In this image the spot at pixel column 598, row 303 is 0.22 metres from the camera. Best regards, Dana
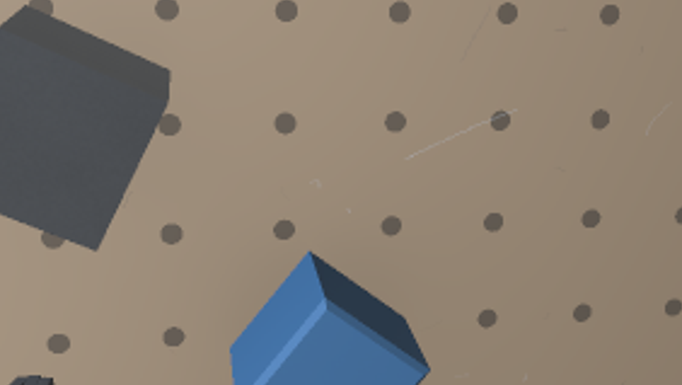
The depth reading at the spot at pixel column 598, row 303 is 0.22 metres.
